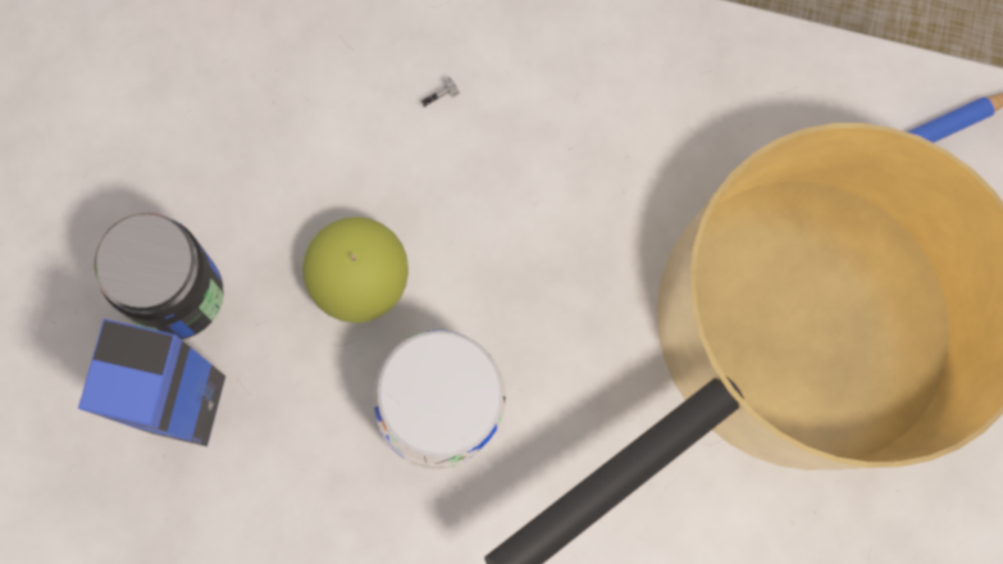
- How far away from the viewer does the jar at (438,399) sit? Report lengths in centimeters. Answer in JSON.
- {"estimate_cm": 71}
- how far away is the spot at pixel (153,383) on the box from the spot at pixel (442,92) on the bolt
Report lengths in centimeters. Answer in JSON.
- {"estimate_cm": 32}
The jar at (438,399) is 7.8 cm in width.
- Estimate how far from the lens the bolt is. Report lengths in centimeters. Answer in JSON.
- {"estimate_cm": 86.6}
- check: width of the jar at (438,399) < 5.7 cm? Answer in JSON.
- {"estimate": false}
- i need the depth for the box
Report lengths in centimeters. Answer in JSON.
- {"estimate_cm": 63.8}
